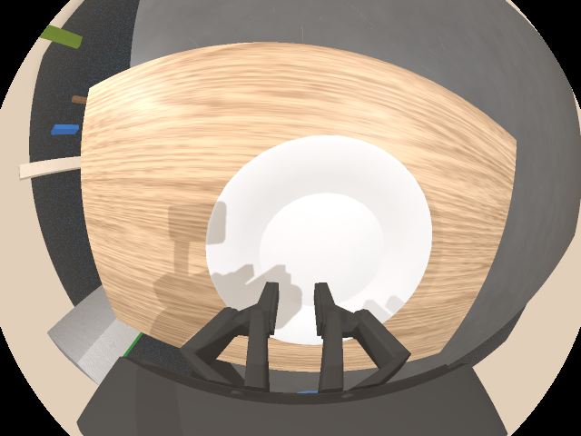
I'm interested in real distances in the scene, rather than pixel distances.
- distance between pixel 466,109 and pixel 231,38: 0.265 m
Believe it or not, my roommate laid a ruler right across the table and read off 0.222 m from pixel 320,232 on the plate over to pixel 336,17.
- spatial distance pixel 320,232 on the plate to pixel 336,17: 0.222 m
